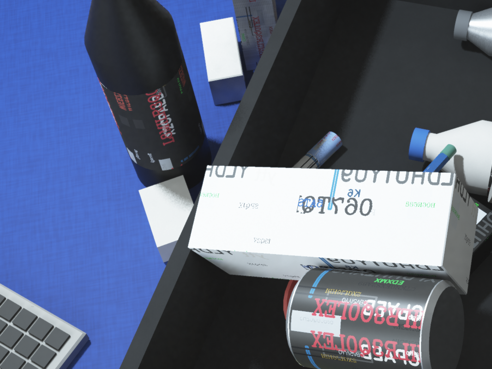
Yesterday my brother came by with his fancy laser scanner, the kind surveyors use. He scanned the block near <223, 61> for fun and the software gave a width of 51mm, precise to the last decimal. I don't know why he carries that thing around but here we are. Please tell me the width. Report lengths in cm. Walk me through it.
Physical size ≈ 5.1 cm (as stated)
There's nothing to calculate: the width is 5.1 cm.
